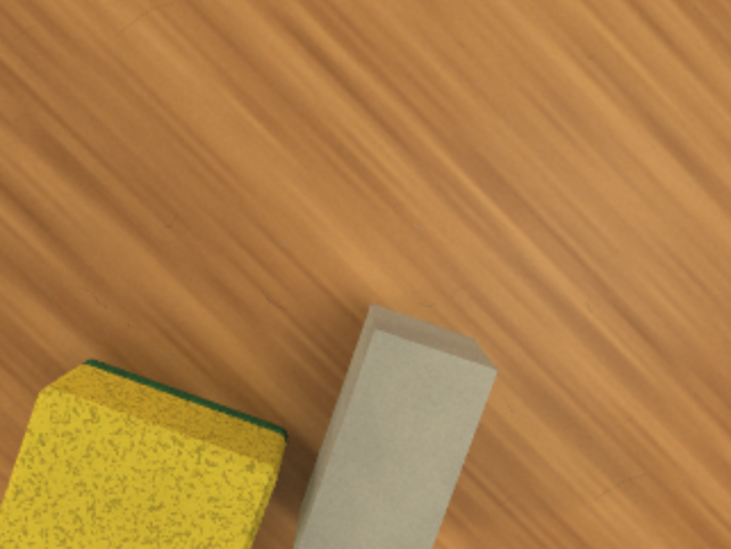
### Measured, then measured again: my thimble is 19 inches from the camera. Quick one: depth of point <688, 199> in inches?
That's 9.2 inches.

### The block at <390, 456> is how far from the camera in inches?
Roughly 7.8 inches from the viewpoint.

